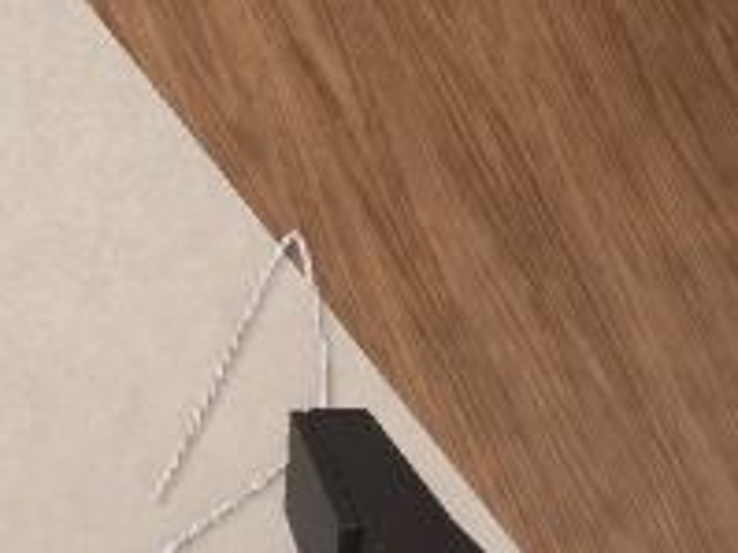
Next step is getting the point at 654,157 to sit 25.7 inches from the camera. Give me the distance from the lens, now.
18.8 inches
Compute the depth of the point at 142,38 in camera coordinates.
17 inches
